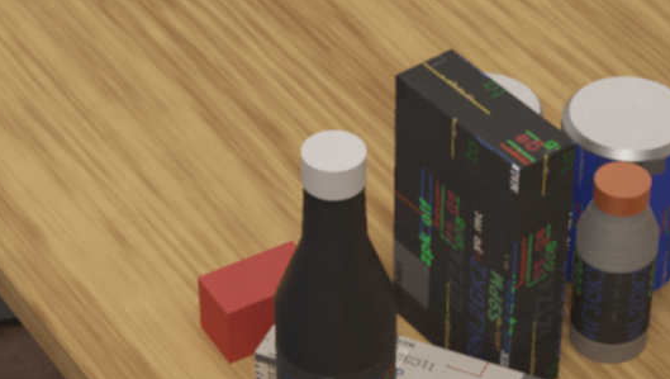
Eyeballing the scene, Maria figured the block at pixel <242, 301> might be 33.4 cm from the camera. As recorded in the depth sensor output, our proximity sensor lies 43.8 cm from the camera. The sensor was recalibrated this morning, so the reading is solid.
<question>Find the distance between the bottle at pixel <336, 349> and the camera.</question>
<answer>About 109.9 cm from the camera.</answer>
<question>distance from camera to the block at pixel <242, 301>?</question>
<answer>That's 126.5 cm.</answer>
